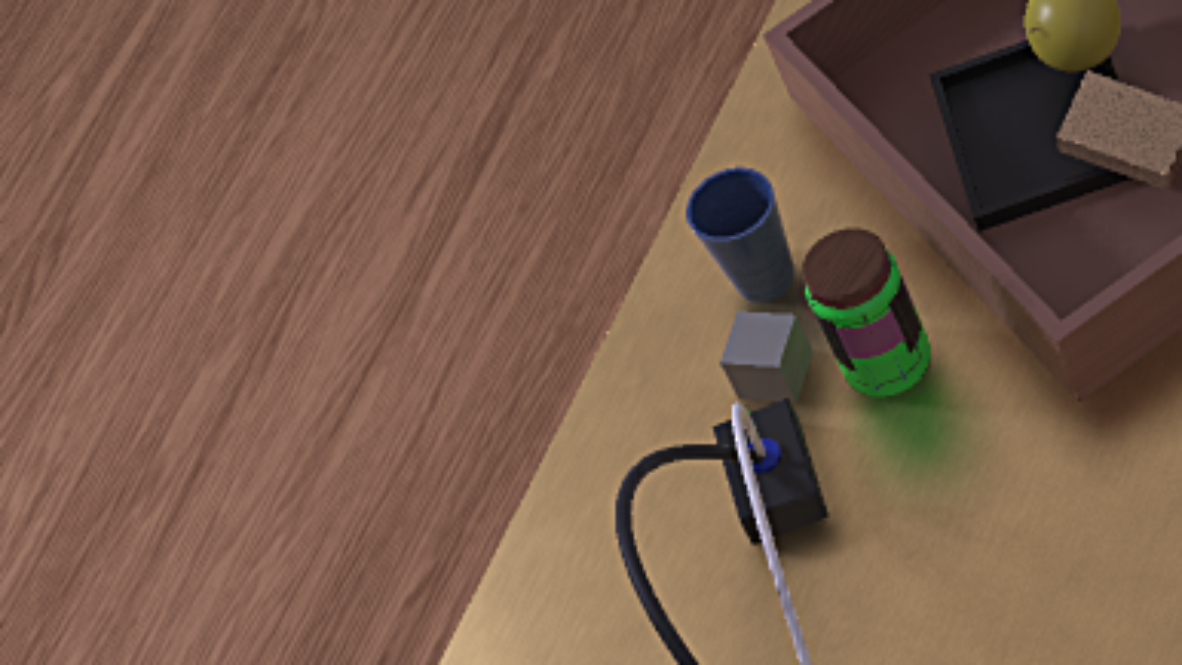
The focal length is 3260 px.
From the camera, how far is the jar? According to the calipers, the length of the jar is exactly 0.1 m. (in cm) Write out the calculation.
True size = 10.0 cm (as stated)
Edges: (830, 233), (901, 389)
Size in the image = √((901 - 830)² + (389 - 233)²) = 171 px
Depth = focal length × true size / size in the image = 3260 × 10.0 / 171 = 190.6 cm
